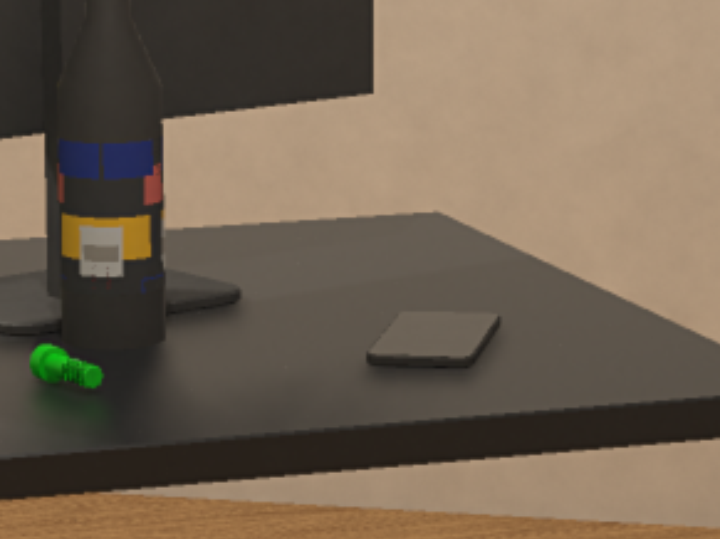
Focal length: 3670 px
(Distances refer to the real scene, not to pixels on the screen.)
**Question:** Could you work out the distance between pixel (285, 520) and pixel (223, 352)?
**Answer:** 2.46 meters.

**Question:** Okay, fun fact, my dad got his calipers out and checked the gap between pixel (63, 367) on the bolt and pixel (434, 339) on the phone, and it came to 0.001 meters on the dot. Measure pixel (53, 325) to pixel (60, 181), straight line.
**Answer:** 0.12 meters.

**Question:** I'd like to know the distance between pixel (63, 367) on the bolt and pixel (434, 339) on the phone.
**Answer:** I think there's been a mix-up: it looks like 0.28 meters, not 0.001 meters.

